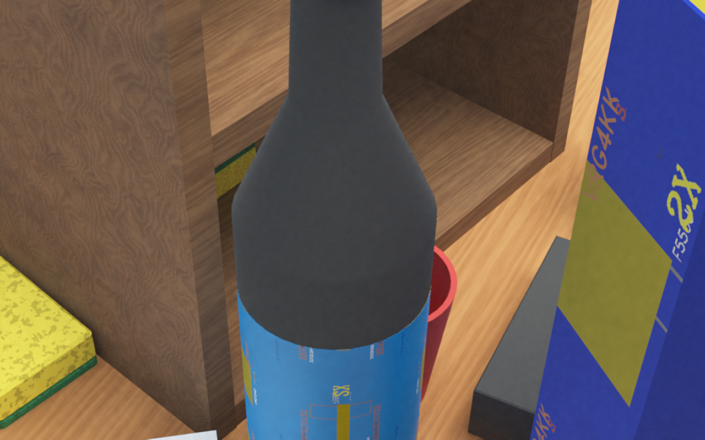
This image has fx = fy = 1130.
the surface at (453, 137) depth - 72.3 centimetres
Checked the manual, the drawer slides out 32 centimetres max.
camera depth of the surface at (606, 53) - 82.4 centimetres
